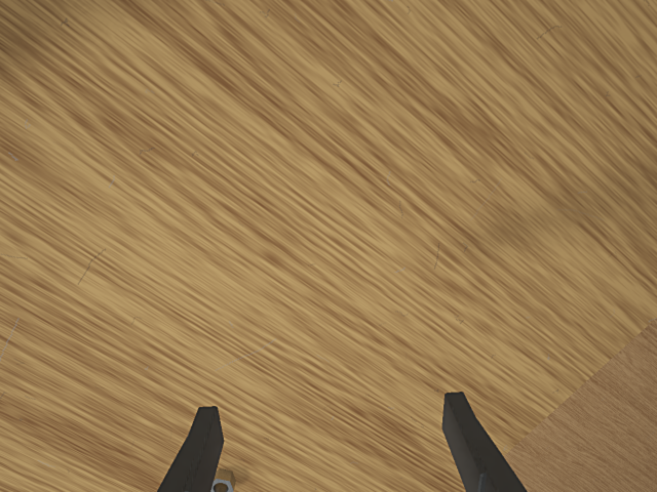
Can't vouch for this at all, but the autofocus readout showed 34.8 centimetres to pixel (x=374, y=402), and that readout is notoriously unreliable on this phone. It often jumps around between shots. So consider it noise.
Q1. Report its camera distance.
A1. 25.8 centimetres

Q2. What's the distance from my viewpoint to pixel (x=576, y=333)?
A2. 24.8 centimetres

